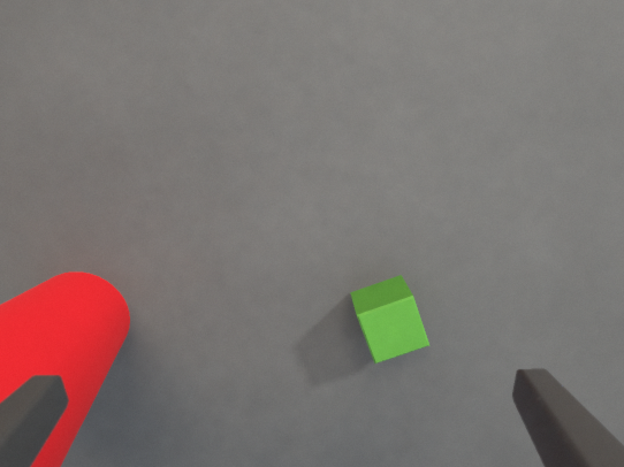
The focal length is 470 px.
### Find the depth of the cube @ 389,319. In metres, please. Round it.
Roughly 0.2 m.

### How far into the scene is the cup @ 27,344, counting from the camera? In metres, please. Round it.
Roughly 0.15 m.

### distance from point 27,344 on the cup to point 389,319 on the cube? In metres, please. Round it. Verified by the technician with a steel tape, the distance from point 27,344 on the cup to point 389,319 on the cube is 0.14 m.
0.14 m.

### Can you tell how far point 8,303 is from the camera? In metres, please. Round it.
Roughly 0.18 m.

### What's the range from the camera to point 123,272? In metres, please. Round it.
Roughly 0.23 m.

